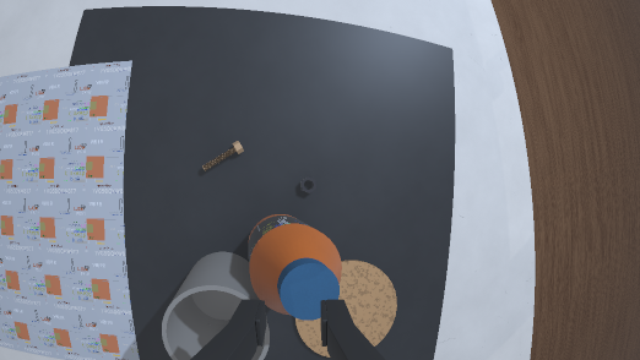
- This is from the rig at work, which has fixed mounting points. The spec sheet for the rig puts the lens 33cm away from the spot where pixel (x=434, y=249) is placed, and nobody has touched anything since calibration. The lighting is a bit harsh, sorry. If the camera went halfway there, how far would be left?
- 16.5cm.
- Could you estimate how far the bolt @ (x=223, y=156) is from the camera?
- About 27.9cm.
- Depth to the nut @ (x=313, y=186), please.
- About 29.7cm.
